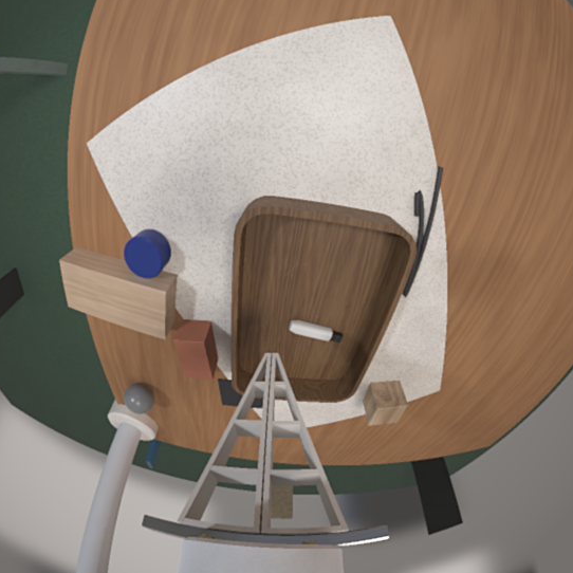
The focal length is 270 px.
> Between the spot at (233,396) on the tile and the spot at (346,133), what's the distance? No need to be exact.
0.31 meters
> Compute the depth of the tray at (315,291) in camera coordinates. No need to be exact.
0.22 meters
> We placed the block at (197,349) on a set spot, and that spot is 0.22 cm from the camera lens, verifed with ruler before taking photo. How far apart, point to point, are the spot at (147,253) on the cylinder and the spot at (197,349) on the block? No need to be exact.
0.09 meters
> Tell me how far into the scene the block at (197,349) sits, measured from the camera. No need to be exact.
That 0.22 cm doesn't fit this picture. I'd estimate 0.22 meters.
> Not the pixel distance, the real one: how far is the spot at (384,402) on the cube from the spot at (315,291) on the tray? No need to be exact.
0.16 meters
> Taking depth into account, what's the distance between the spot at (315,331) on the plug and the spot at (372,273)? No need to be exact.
0.07 meters
